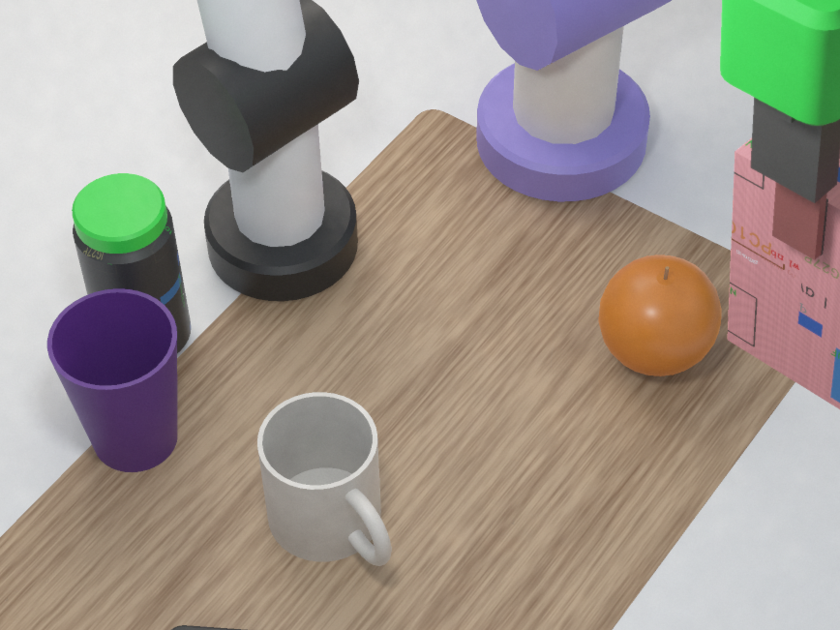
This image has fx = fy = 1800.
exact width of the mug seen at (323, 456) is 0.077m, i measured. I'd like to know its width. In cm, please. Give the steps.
Actual span = 7.7 cm (your figure)
There's nothing to calculate: the width is 7.7 cm.
